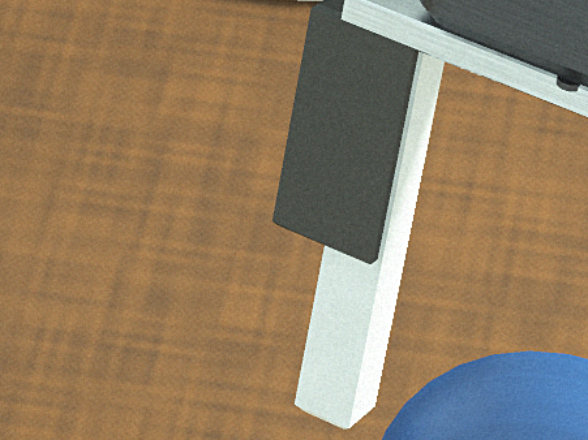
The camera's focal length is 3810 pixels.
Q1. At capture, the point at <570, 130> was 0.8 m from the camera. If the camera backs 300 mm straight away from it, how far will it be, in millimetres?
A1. It works out to 1100 mm.

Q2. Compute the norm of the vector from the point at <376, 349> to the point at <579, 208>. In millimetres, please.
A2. 230 mm

